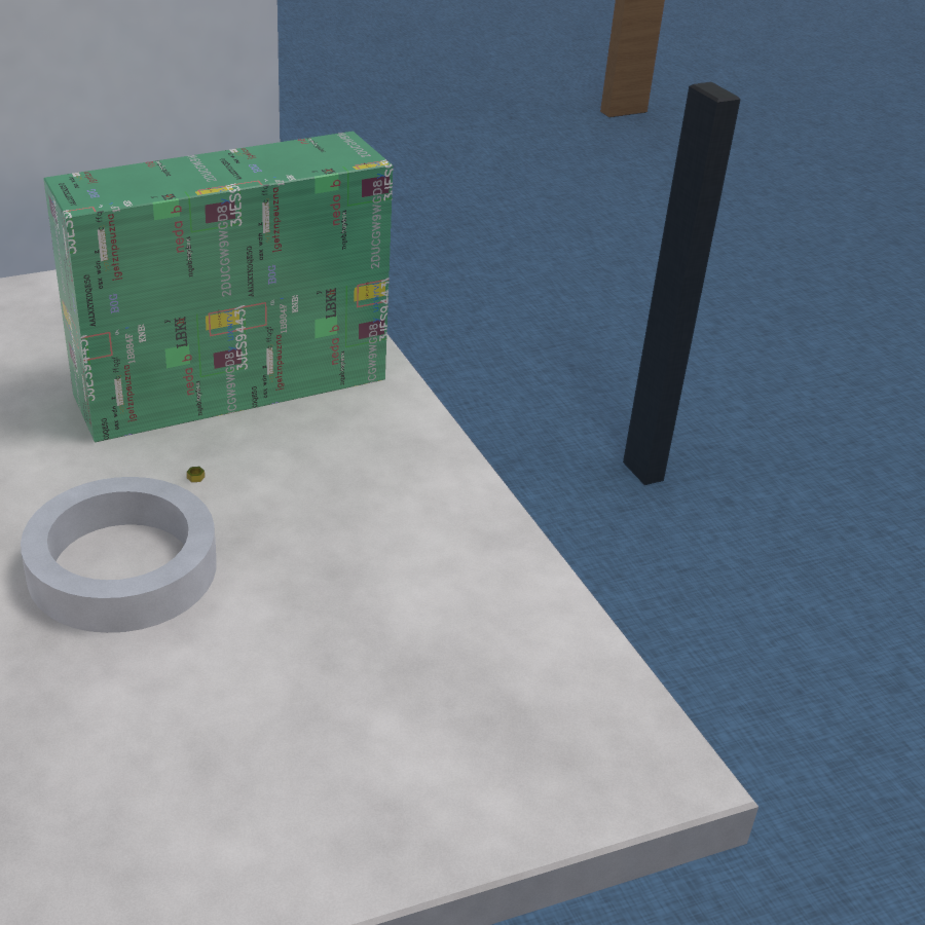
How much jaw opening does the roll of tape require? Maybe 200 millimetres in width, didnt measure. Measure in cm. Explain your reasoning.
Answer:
Depth ≈ 65.7 cm
Opposite edges: (24, 567), (214, 542)
Span in pixels = √((214 - 24)² + (567 - 542)²) = 192 px
Focal length ≈ 1240 px
Actual span = depth · span in pixels / focal length = 65.7 · 192 / 1240 = 10.2 cm
